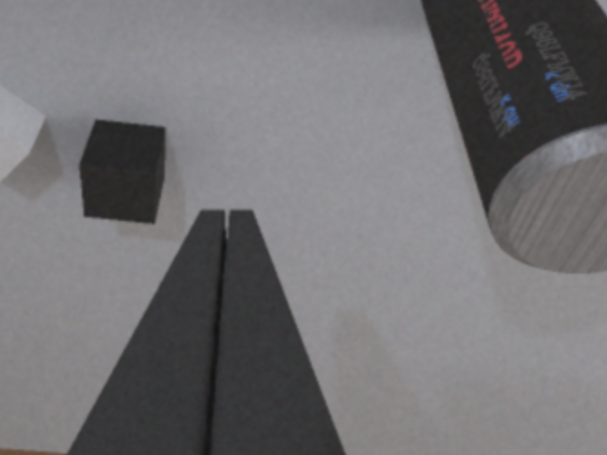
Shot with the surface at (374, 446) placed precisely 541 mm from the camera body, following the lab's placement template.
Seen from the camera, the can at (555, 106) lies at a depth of 155 mm.
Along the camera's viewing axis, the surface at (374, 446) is 541 mm out.
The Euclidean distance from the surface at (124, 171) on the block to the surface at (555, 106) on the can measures 181 mm.
